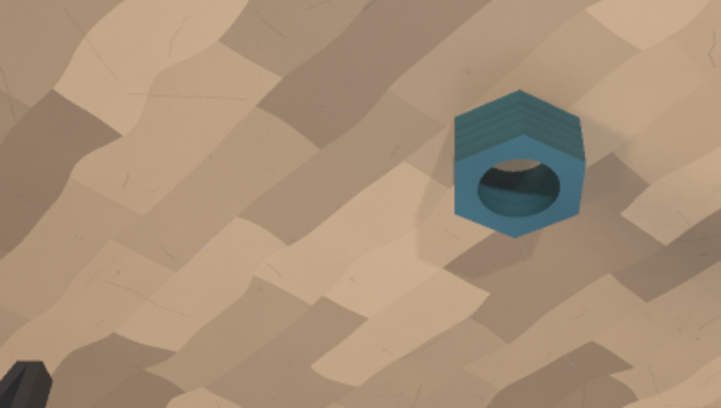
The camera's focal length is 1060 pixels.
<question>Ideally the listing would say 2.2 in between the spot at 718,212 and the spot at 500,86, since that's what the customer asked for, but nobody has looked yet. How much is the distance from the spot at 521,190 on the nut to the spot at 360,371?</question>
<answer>3.3 in</answer>
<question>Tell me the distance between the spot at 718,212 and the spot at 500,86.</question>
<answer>2.5 in</answer>
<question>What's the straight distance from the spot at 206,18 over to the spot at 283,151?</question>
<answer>1.4 in</answer>
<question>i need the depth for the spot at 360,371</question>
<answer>11.1 in</answer>
